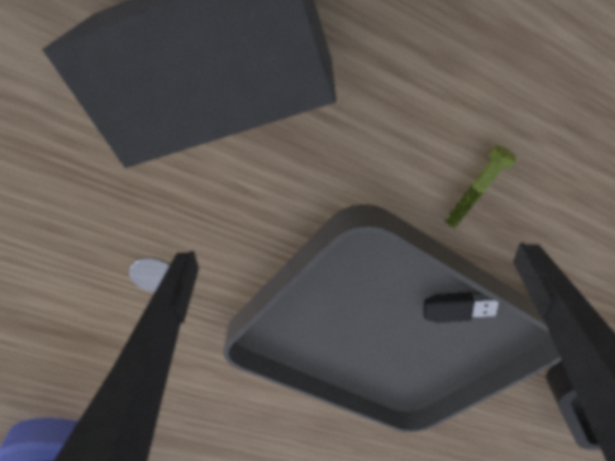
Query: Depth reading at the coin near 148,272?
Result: around 214 mm
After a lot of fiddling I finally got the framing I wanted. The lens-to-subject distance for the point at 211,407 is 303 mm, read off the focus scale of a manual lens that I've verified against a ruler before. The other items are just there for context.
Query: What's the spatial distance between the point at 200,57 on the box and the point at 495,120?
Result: around 111 mm
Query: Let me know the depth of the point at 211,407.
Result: 303 mm
